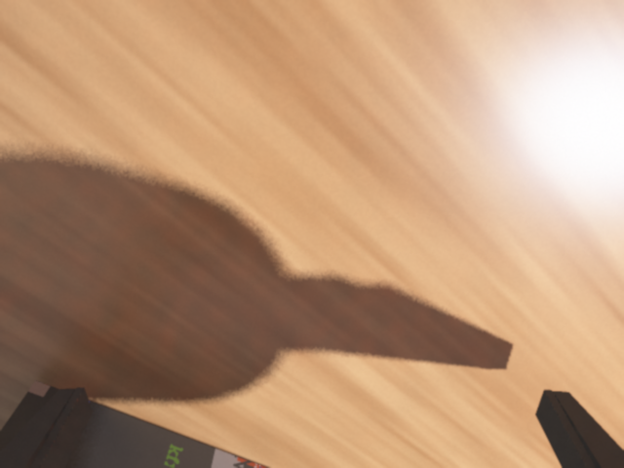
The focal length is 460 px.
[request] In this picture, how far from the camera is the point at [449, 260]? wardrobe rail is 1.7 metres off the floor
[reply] ~0.107 metres
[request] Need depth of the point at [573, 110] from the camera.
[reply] ~0.089 metres
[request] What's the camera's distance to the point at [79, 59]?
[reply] ~0.086 metres
